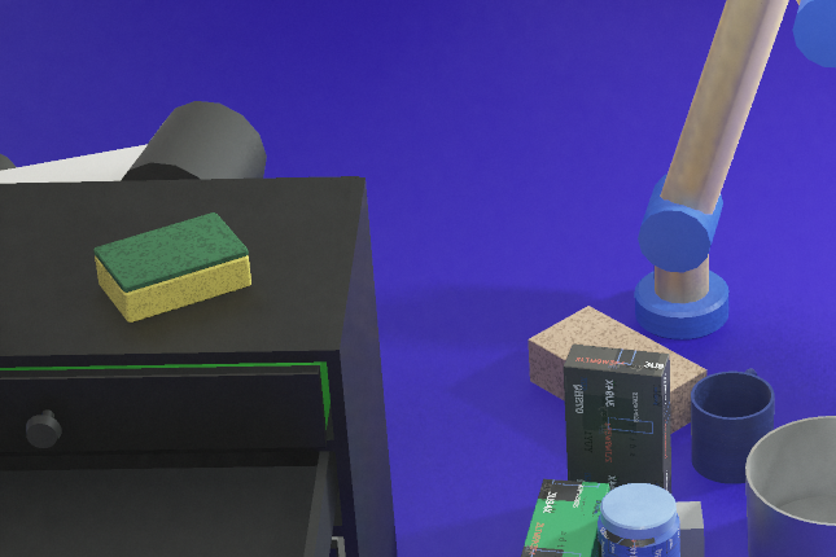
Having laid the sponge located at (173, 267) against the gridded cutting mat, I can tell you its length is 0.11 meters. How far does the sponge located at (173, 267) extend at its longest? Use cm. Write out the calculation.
Real size ≈ 11.0 cm (given)
There's nothing to calculate: the length is 11.0 cm.
